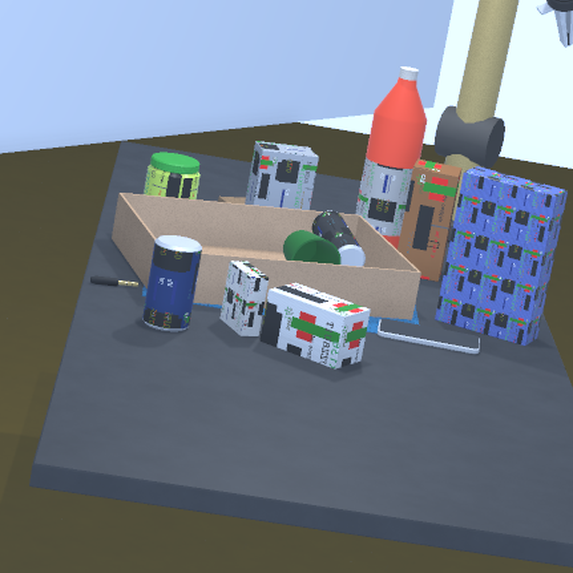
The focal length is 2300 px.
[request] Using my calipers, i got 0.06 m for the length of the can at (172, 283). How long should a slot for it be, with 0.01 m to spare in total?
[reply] 0.07 m
